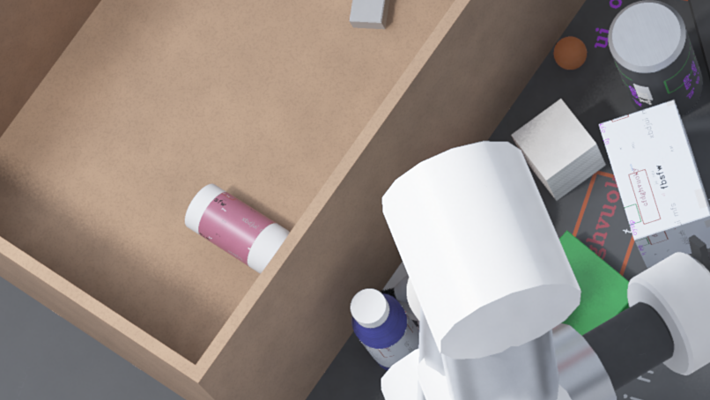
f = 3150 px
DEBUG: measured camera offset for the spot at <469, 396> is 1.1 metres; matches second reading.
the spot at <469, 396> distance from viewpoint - 1.1 metres
